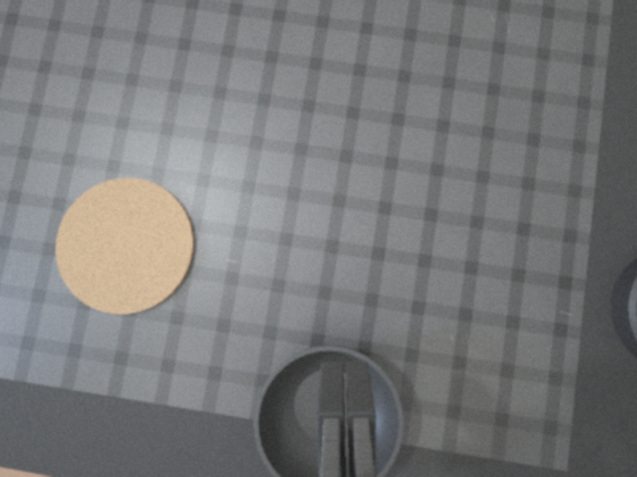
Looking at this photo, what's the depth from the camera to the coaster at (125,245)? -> About 11.3 inches.
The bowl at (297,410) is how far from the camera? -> About 10.6 inches.
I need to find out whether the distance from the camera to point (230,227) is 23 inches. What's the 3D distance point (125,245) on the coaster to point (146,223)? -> About 0.9 inches.
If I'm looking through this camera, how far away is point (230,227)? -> About 11.4 inches.
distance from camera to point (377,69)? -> About 11.5 inches.
